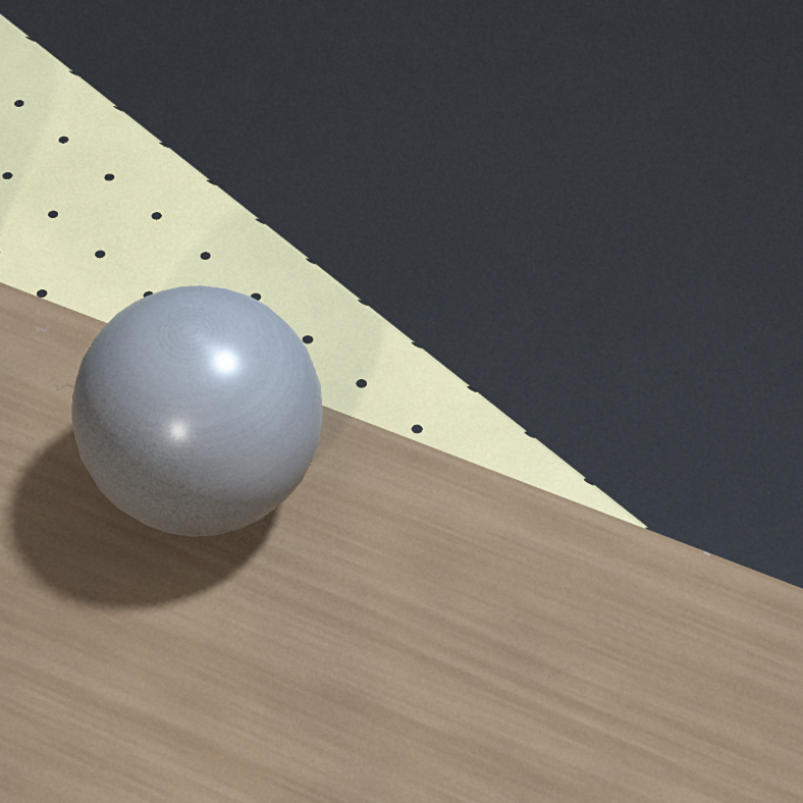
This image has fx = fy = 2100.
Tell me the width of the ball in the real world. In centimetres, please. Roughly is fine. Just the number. 6
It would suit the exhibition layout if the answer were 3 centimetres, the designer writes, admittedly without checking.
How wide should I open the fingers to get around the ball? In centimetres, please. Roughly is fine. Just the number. 6
